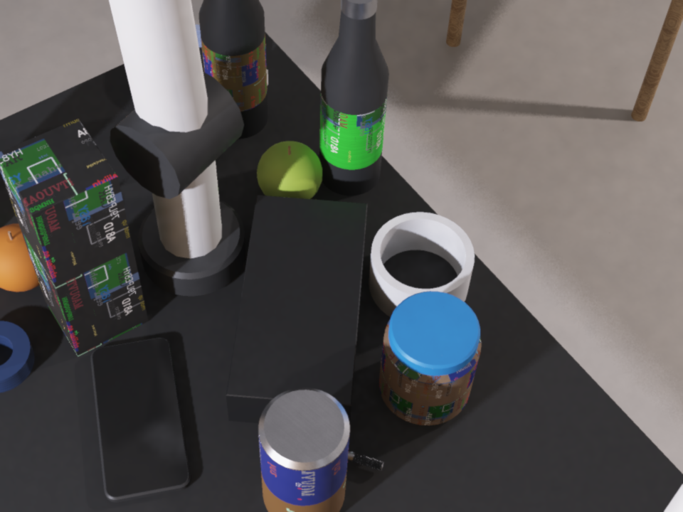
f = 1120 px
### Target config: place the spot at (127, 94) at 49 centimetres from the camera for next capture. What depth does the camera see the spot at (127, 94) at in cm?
115.2 centimetres.

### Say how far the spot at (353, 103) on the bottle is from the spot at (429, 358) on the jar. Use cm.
24.5 centimetres.

